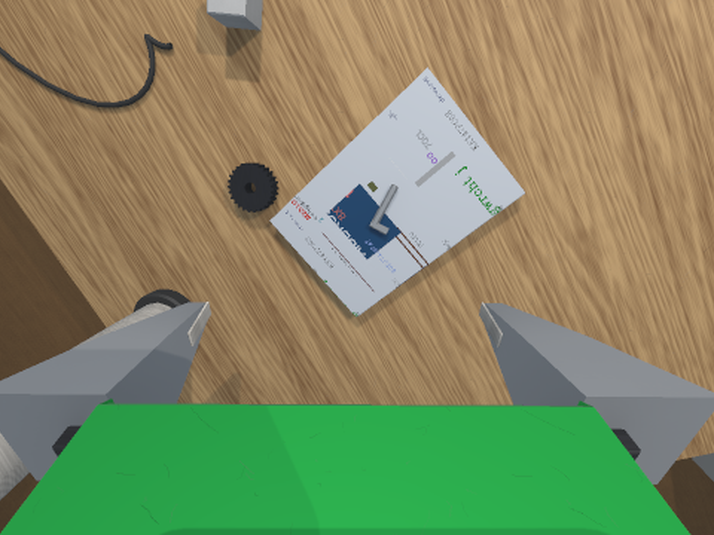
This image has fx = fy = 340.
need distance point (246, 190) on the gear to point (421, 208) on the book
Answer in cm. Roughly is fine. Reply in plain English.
Approximately 20 cm.
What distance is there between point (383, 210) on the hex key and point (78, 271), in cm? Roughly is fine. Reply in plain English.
About 44 cm.
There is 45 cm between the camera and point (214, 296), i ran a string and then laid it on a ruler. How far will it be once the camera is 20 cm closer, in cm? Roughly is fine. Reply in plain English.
It works out to 25 cm.
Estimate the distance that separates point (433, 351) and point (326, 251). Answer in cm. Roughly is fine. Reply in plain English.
18 cm
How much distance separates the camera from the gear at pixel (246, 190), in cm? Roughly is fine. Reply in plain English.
The camera is 38 cm from the gear at pixel (246, 190).
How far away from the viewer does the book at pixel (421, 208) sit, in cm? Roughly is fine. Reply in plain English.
Depth: 36 cm.
